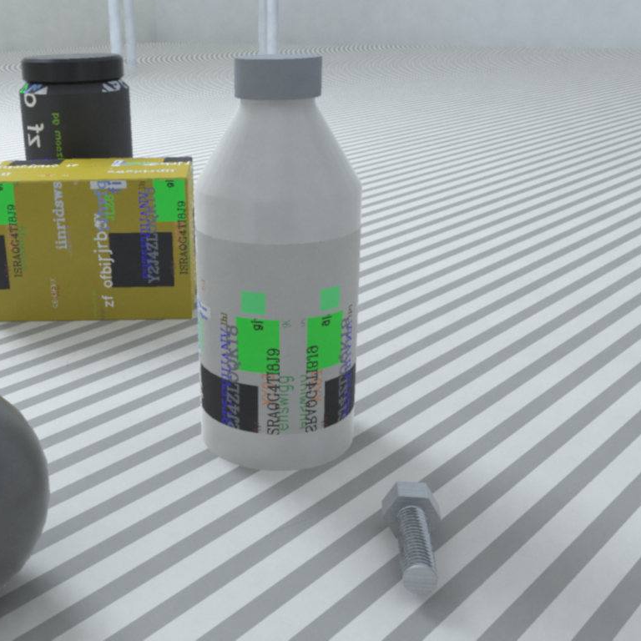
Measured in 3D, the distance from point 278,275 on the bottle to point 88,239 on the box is 19cm.
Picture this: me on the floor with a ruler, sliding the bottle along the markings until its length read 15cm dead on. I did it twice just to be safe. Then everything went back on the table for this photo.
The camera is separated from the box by 46cm.
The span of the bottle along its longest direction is 15cm.
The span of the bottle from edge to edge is 6cm.
